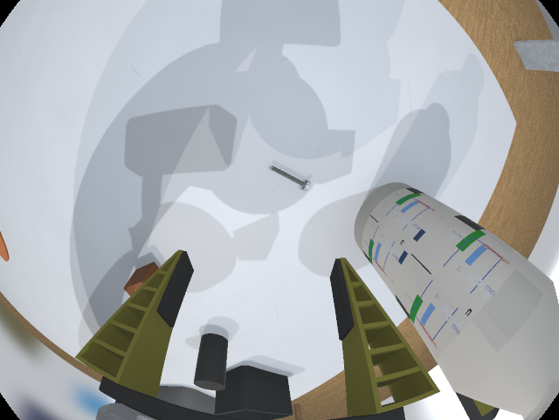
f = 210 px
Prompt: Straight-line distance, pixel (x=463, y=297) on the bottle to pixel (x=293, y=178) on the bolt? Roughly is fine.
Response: 4 inches

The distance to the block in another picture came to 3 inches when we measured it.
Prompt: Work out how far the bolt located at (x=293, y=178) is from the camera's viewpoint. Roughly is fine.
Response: 5 inches

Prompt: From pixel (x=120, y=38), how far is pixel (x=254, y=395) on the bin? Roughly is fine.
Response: 15 inches

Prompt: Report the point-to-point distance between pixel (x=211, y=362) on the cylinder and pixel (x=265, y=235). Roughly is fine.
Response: 6 inches

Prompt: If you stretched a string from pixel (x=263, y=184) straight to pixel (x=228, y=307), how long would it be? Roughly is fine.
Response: 5 inches

